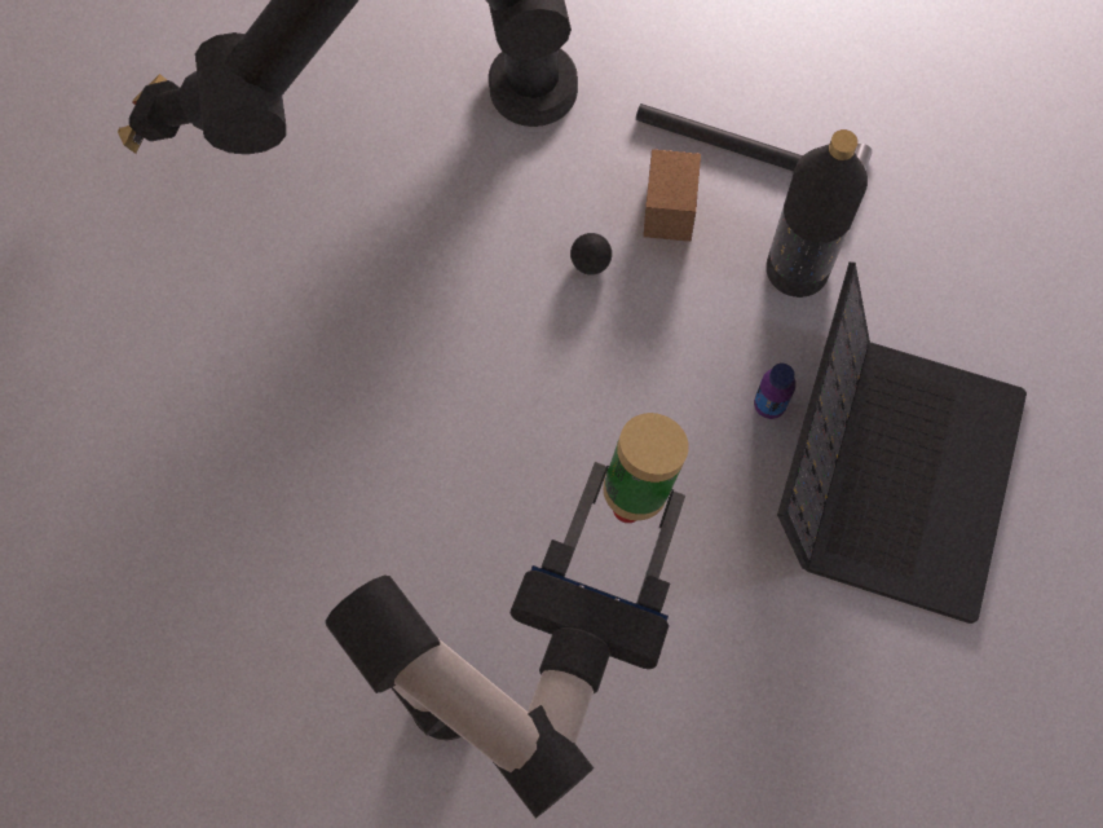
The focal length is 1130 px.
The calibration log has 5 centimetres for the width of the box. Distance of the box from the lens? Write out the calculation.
Physical span ≈ 5.0 cm (given)
Opposite edges: (647, 193), (696, 197)
Span in pixels = √((696 − 647)² + (197 − 193)²) = 49 px
Depth = focal length × physical span / span in pixels = 1130 × 5.0 / 49 = 115.3 cm
